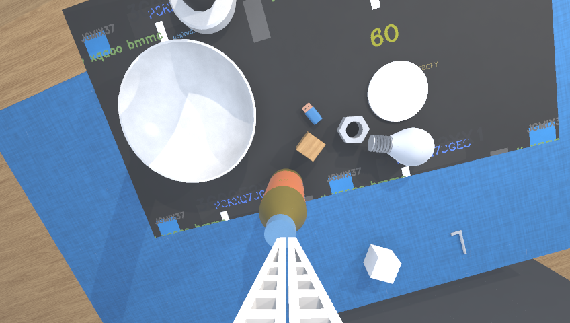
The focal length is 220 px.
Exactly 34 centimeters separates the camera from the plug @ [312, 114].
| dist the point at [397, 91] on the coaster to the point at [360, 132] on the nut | 8.2 centimeters |
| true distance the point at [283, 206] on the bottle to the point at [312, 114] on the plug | 16.3 centimeters |
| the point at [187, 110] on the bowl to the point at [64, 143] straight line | 22.4 centimeters |
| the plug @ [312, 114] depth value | 34 centimeters |
